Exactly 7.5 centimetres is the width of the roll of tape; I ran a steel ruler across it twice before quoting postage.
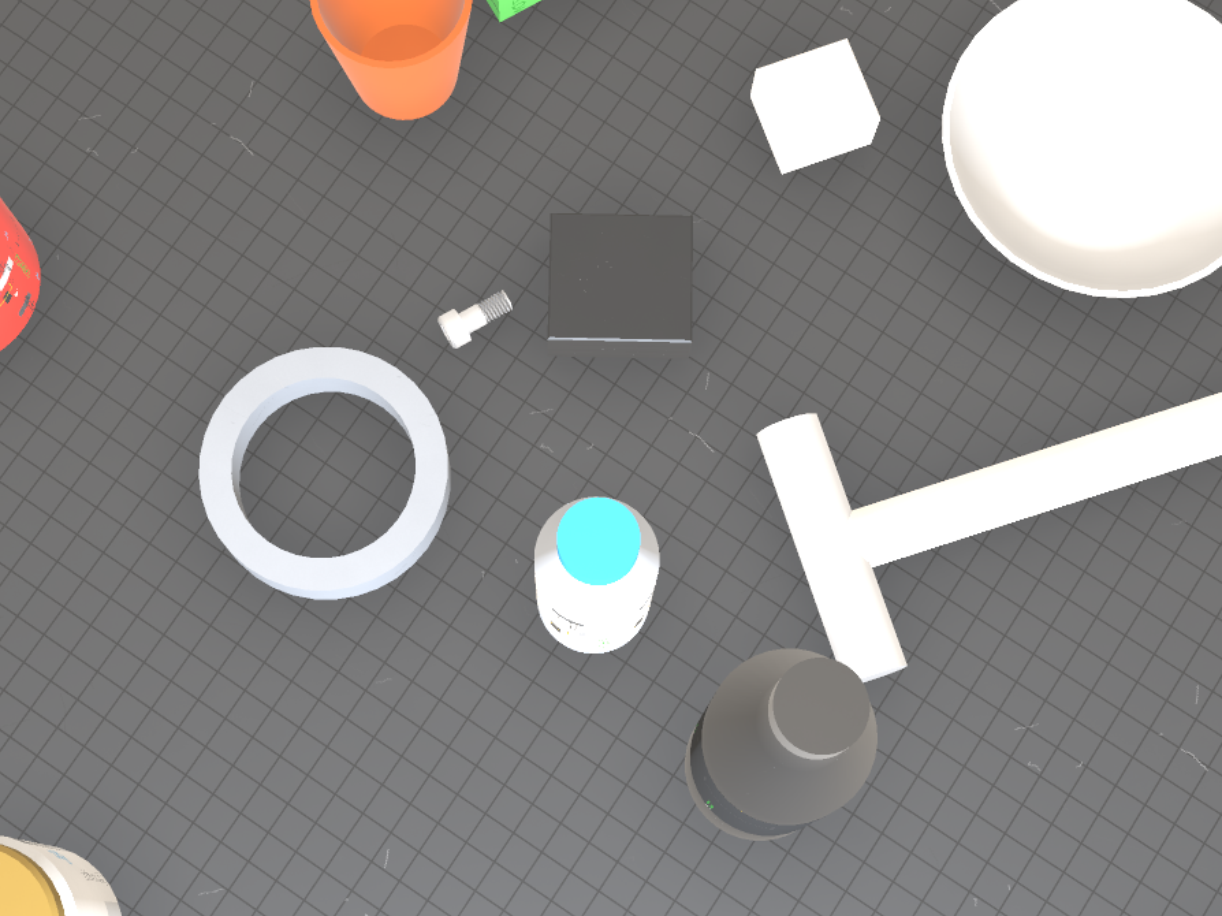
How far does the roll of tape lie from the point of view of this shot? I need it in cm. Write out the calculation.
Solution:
Physical span = 7.5 cm (from the question)
Edge pixels: (214, 528), (436, 417)
Span in pixels = sqrt((436 - 214)**2 + (528 - 417)**2) = 248 px
Focal length ~ 2250 px
Depth = focal length * physical span / span in pixels = 2250 * 7.5 / 248 = 68.0 cm
